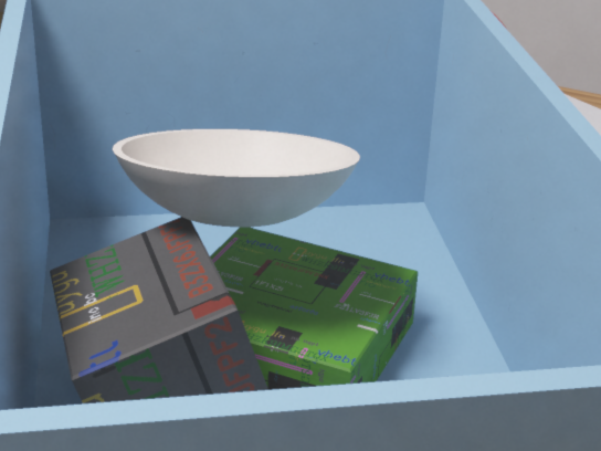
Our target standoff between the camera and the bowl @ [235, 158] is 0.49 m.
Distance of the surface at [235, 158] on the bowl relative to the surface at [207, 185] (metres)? 0.079 m
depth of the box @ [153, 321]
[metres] 0.349 m
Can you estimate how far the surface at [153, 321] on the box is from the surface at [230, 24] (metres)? 0.193 m
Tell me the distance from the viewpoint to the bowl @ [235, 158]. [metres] 0.446 m
